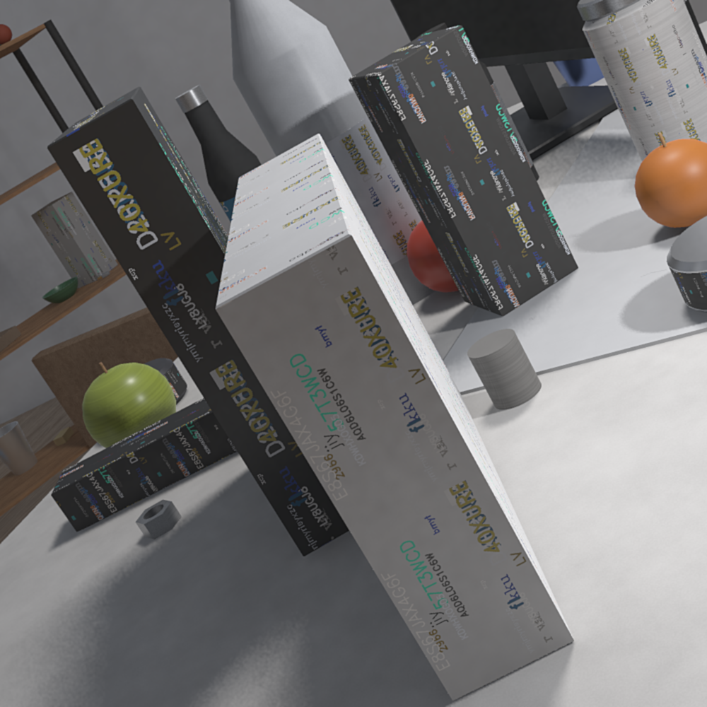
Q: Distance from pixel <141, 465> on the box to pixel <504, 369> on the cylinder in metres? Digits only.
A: 0.321
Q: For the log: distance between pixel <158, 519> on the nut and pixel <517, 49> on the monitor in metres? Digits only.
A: 0.676
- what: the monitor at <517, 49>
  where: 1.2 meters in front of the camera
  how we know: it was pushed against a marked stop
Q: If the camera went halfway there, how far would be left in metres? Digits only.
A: 0.6
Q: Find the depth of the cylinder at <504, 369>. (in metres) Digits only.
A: 0.676
